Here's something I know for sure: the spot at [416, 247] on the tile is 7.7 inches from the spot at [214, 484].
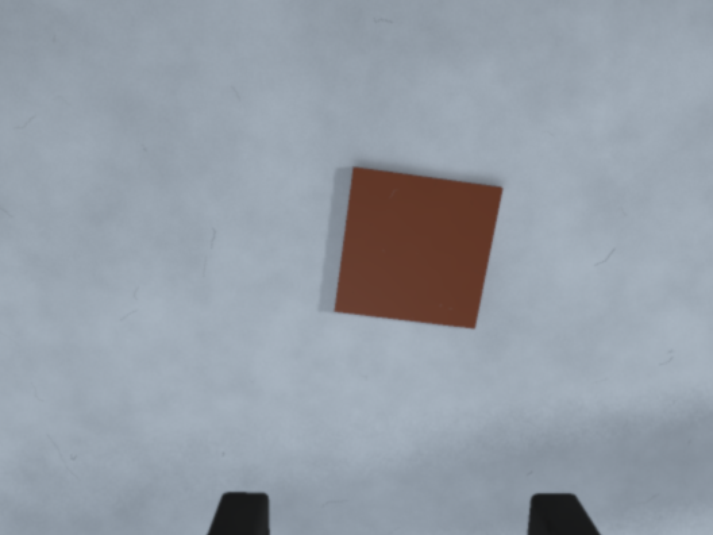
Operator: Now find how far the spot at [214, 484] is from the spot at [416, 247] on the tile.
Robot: 7.7 inches
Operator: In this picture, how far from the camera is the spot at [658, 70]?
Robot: 11.4 inches
